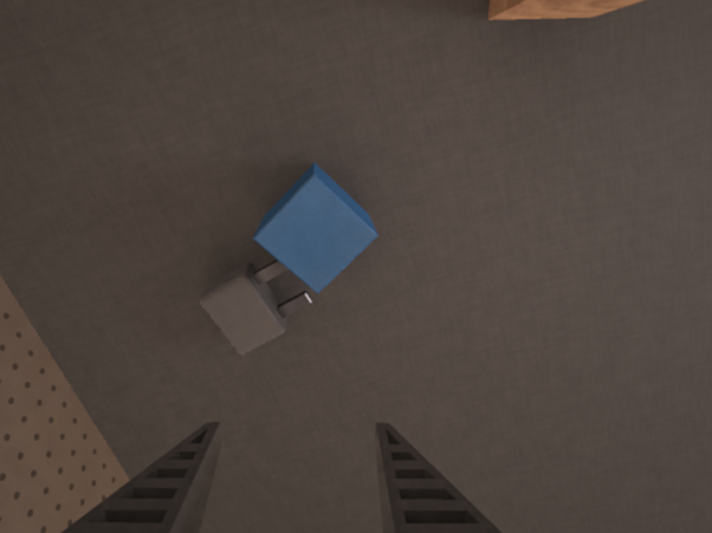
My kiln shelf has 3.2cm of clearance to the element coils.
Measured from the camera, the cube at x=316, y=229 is 17cm away.
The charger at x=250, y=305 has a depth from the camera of 19.8cm.
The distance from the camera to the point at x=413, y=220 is 21.1cm.
